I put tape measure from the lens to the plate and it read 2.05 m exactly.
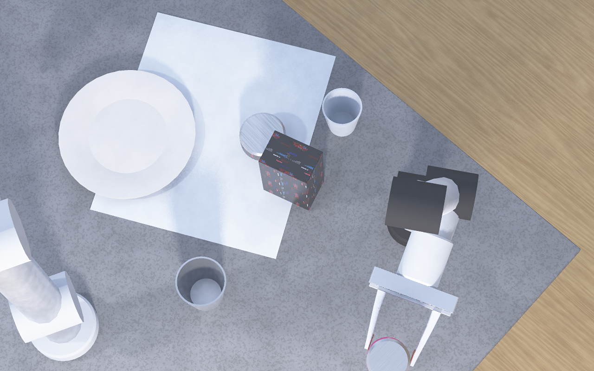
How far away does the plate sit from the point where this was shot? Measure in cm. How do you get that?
Distance from the camera ≈ 205.0 cm (your figure)
There's nothing to calculate: the depth is 205.0 cm.
